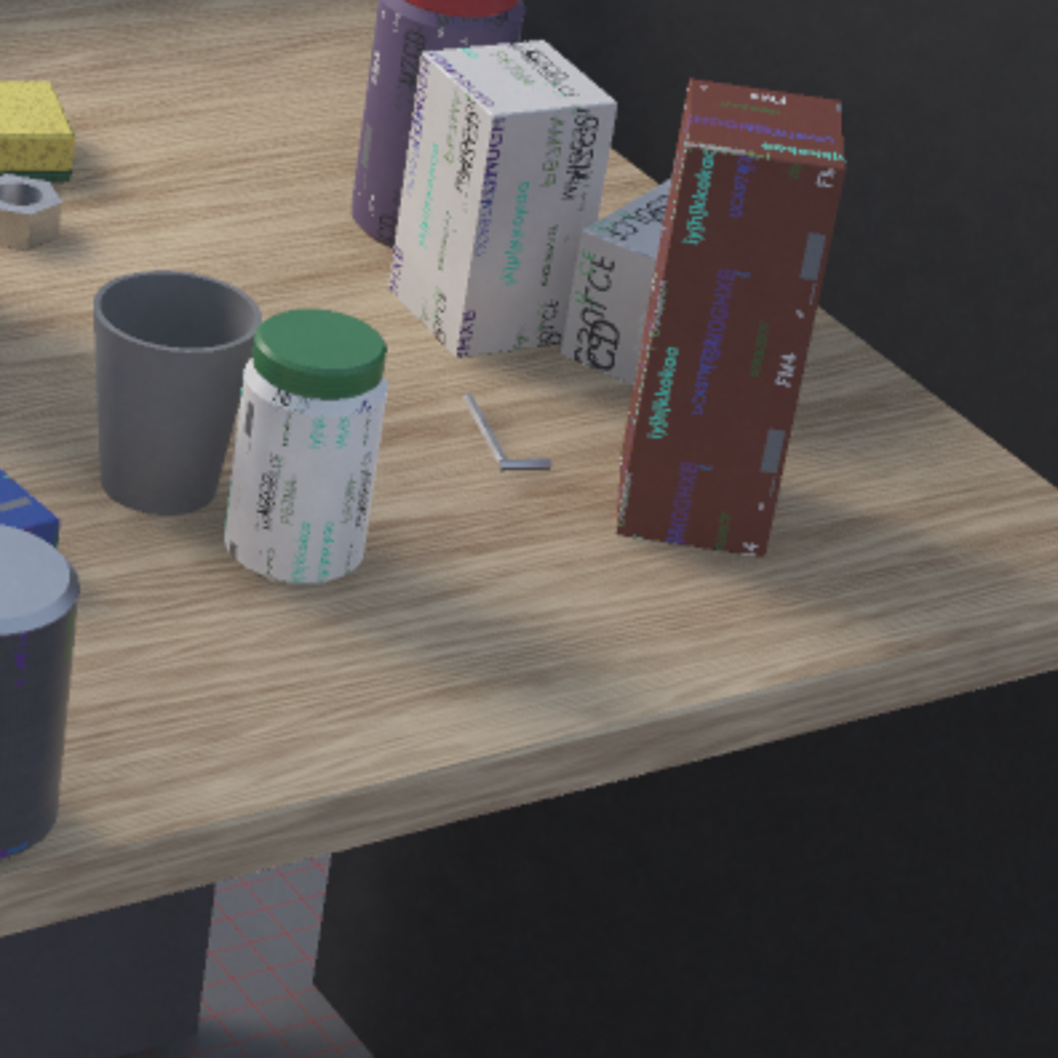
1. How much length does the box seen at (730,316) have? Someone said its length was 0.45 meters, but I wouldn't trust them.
0.2 meters
